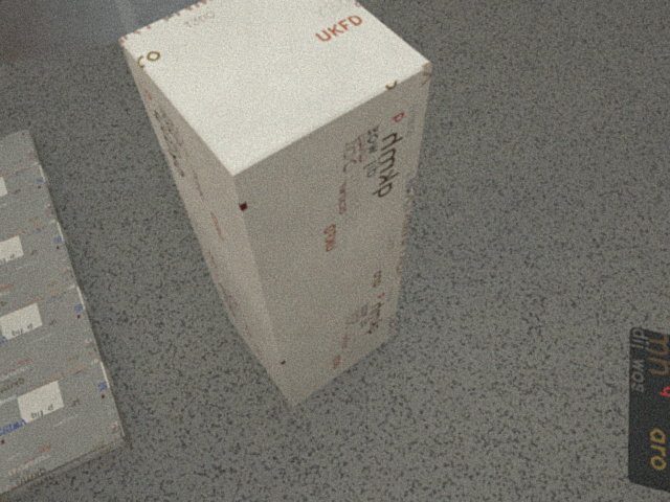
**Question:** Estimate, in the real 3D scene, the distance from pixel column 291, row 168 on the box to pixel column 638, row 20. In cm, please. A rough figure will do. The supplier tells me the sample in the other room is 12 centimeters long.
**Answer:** Approx. 43 centimeters

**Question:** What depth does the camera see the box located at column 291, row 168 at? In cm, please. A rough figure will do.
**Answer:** Approx. 17 centimeters

